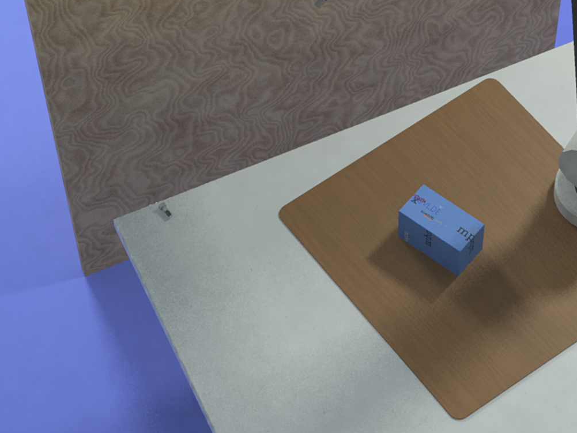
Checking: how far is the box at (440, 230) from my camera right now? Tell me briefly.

Somewhere near 10.9 ft.

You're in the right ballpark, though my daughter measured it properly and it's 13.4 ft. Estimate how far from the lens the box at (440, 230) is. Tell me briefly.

That's given as 13.4 ft.

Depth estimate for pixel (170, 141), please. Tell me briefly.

Depth: 15.5 ft.

